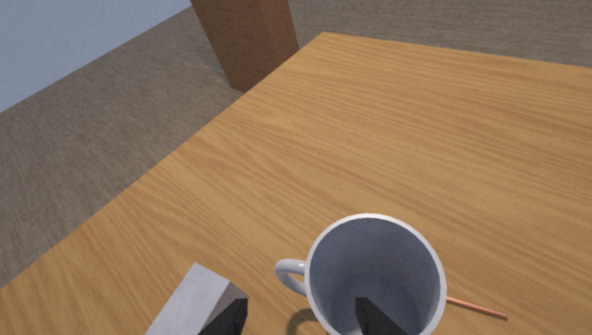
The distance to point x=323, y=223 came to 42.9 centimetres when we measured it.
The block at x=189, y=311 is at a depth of 32.1 centimetres.
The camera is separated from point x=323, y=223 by 42.9 centimetres.
